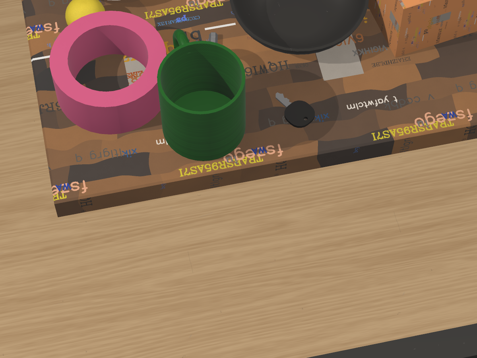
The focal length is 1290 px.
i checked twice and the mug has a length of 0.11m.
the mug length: 0.11m
